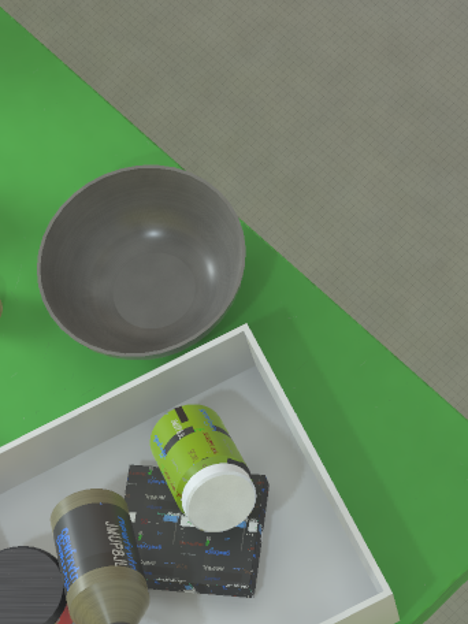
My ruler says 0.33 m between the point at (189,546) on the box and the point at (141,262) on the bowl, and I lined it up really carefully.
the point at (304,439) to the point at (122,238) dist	0.34 m
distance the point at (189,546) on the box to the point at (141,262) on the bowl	0.33 m
